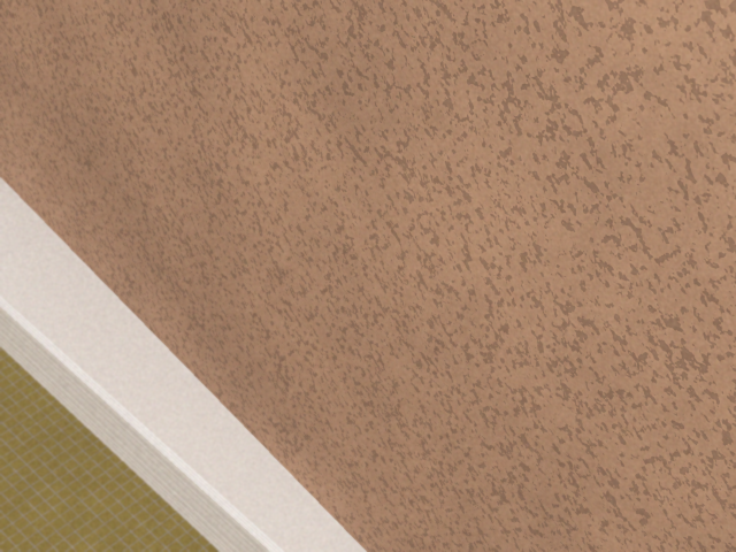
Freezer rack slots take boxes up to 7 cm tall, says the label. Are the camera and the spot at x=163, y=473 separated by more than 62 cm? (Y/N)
N
